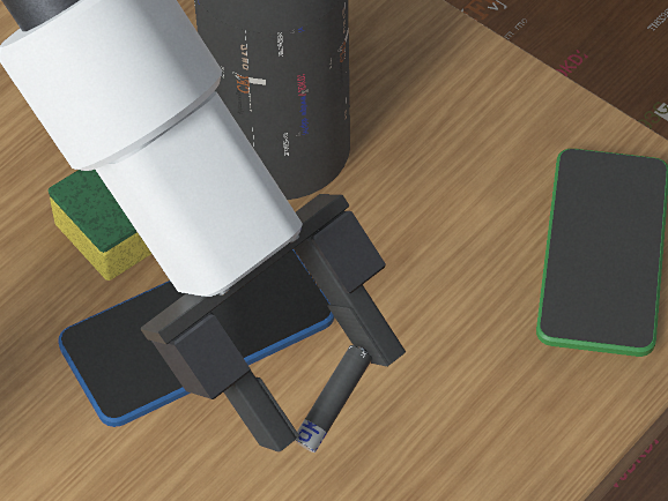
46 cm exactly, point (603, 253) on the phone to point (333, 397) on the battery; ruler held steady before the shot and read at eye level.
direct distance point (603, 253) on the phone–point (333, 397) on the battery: 46 cm.
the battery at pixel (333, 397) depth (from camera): 82 cm.
